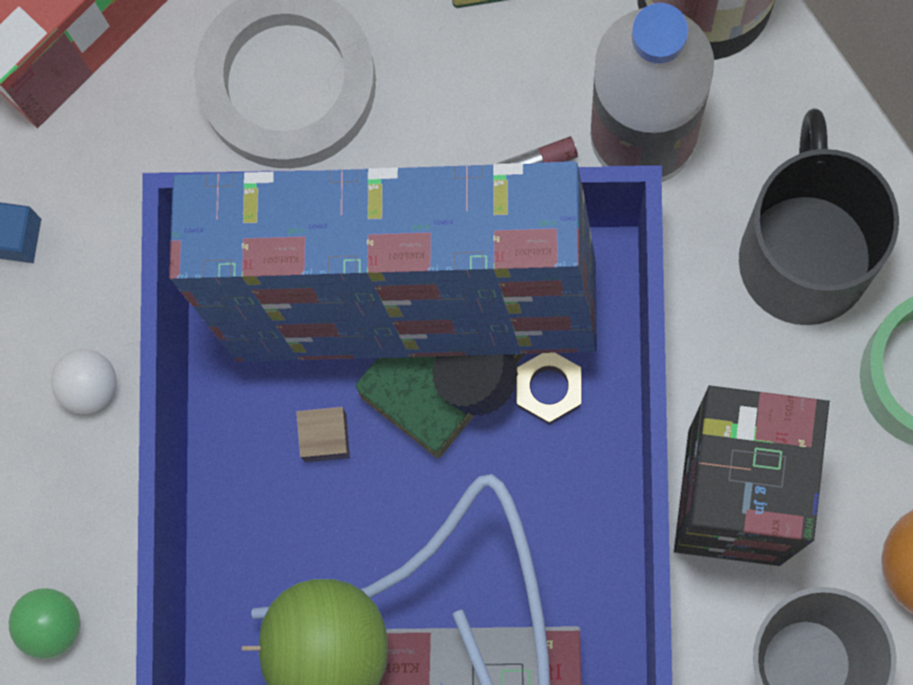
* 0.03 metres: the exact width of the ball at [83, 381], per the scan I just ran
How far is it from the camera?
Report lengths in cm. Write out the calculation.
Physical span = 3.0 cm, as given
Opposite edges: (60, 358), (106, 404)
Span in the image = √((106 - 60)² + (404 - 358)²) = 65 px
Focal length ≈ 2260 px
Distance from the camera = focal length × physical span / span in the image = 2260 × 3.0 / 65 = 104.3 cm
